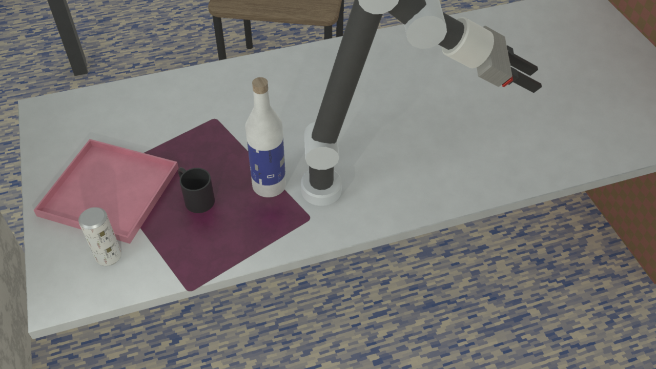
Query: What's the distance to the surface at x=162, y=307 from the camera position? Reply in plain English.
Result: In camera coordinates, the surface at x=162, y=307 has a depth of 2.04 m.
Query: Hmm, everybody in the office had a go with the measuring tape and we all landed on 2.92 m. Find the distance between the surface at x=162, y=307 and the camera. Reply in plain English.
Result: The camera sees the surface at x=162, y=307 at a depth of 2.92 m.
